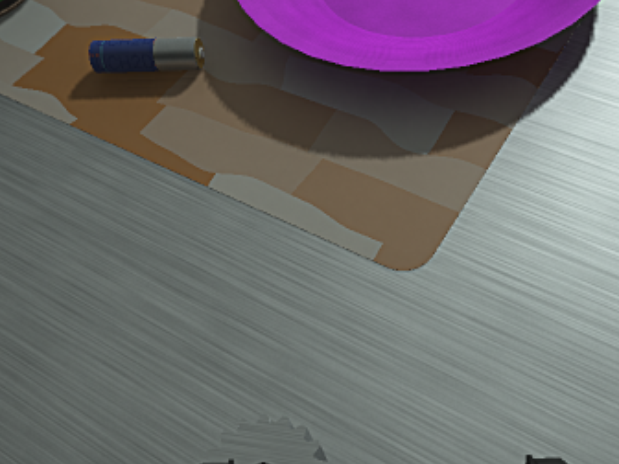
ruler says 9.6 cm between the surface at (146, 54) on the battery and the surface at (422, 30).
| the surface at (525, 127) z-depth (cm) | 22.5 |
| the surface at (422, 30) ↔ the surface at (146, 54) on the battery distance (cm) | 9.6 |
